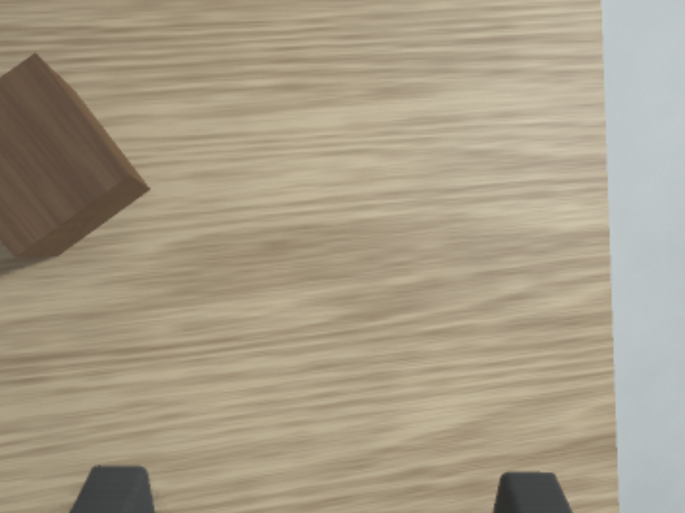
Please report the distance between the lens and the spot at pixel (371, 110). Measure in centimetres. Its depth is about 24.4 cm.
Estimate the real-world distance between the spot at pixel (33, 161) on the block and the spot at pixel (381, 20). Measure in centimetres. Straight line: 14.2 cm.
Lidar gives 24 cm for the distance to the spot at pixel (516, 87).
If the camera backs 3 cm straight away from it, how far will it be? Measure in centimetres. That would be 27 cm.
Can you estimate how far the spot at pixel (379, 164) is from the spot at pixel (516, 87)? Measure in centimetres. I get 6.3 cm.
